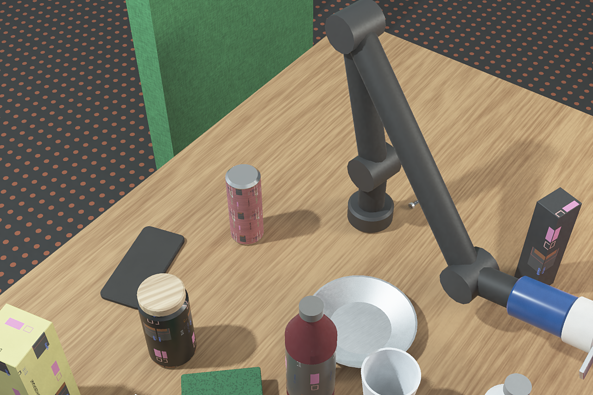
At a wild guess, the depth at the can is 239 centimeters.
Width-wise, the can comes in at 5.1 centimeters.
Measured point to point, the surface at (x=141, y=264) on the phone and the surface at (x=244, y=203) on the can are 19 centimeters apart.
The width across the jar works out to 6.6 centimeters.
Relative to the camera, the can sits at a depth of 120.1 centimeters.
